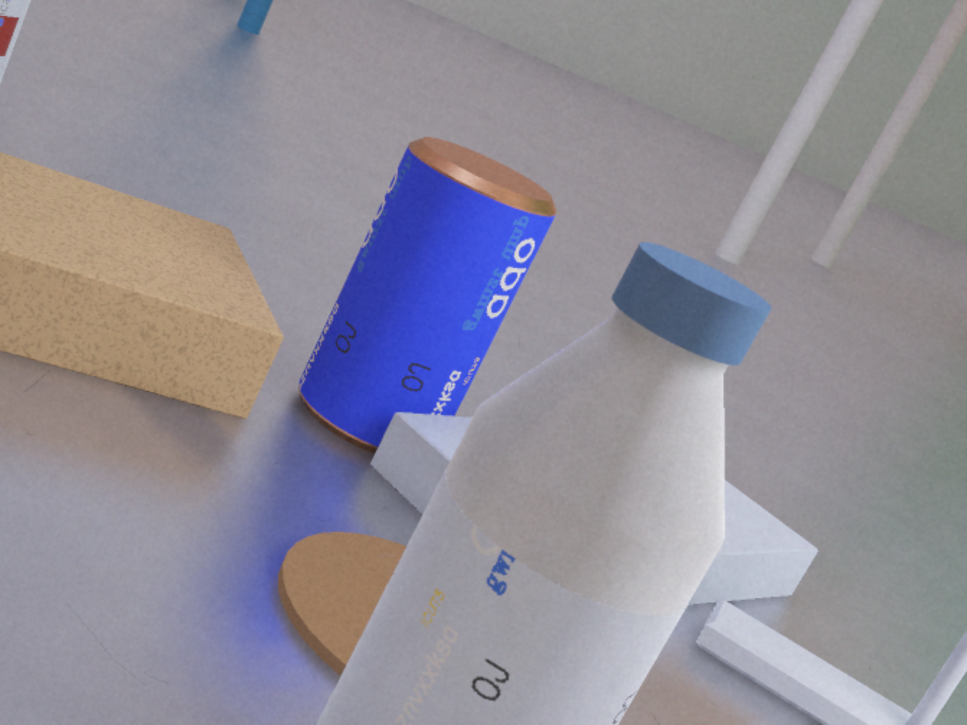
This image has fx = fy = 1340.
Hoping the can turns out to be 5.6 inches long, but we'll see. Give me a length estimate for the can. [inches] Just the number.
5.1

